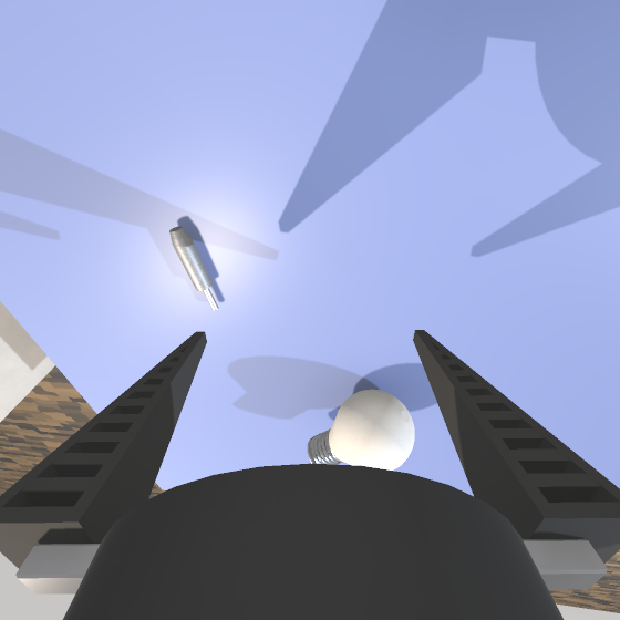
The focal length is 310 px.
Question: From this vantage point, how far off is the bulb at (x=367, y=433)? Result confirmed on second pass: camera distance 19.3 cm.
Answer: 19.3 cm

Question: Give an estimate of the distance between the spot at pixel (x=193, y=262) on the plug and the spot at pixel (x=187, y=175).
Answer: 4.4 cm

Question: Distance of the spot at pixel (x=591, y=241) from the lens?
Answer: 14.4 cm

